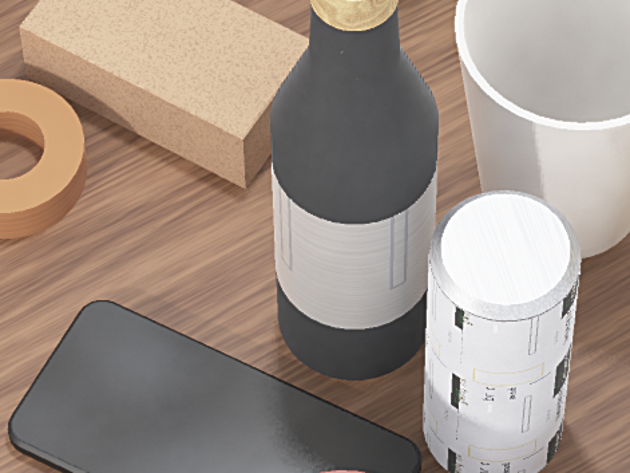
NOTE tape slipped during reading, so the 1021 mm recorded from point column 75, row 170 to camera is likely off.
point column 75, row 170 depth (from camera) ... 1345 mm
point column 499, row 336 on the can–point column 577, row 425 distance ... 127 mm
